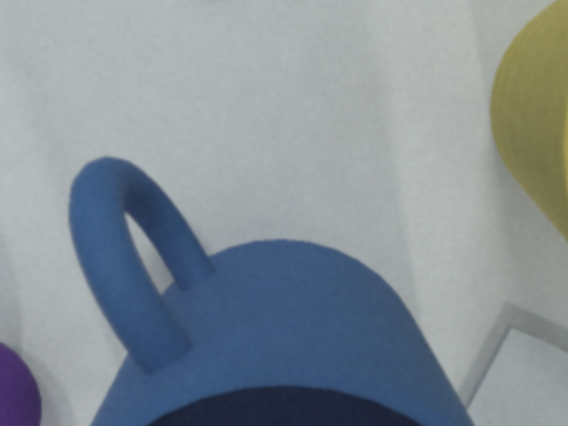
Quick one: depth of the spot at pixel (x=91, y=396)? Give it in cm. 20.8 centimeters
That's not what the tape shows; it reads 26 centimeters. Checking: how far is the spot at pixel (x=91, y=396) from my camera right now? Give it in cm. 26 centimeters
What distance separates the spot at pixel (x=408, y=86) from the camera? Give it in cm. 24.1 centimeters
